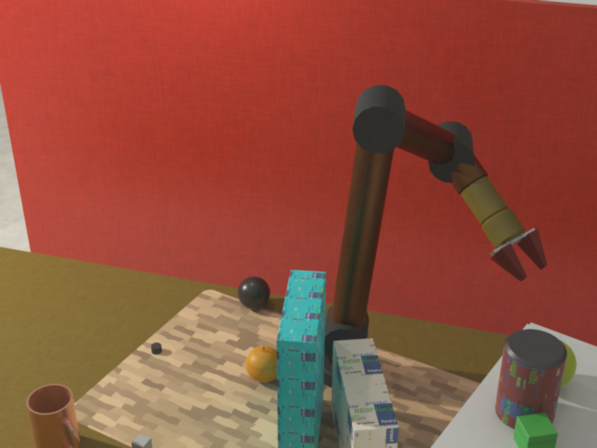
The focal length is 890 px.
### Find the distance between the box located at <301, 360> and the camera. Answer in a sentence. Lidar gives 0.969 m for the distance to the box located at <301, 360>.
The distance between the lens and the box located at <301, 360> is 0.969 m.

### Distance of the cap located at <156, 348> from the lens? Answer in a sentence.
The camera is separated from the cap located at <156, 348> by 1.249 m.

